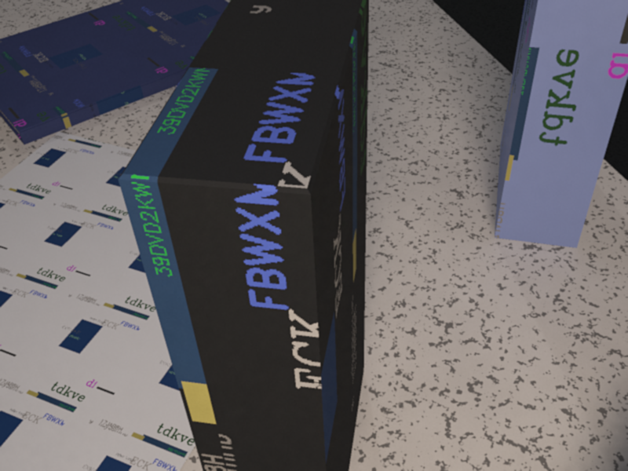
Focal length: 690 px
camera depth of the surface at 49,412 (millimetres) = 300
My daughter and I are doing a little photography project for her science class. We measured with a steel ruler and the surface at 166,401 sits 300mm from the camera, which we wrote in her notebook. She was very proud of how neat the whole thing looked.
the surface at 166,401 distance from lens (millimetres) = 300
